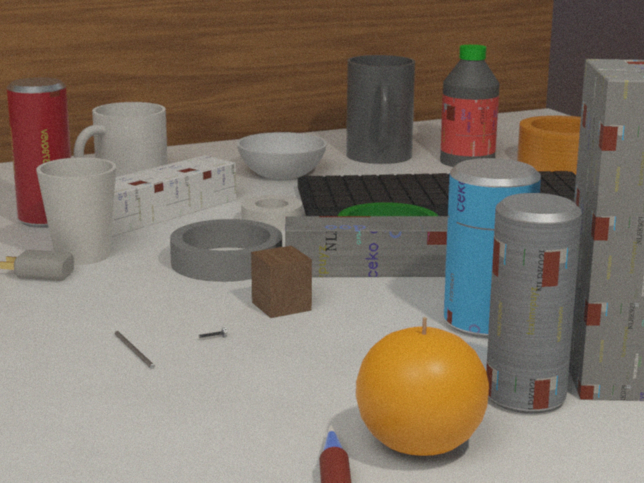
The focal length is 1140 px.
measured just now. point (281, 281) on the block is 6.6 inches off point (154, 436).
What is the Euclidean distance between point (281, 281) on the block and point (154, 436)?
The direct distance between point (281, 281) on the block and point (154, 436) works out to 6.6 inches.
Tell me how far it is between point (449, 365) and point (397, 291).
Straight-line distance, point (449, 365) to point (397, 291): 9.2 inches.
